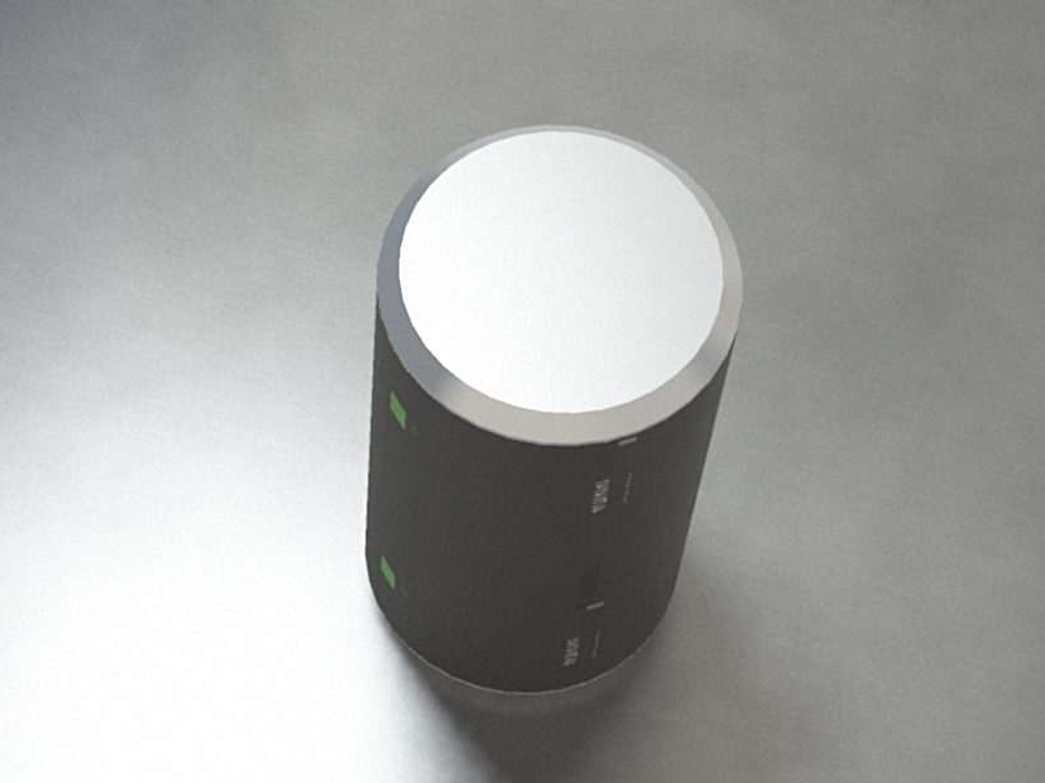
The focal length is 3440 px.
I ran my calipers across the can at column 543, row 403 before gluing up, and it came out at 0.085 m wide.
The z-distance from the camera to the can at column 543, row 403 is 0.804 m.
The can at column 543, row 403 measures 0.085 m across.
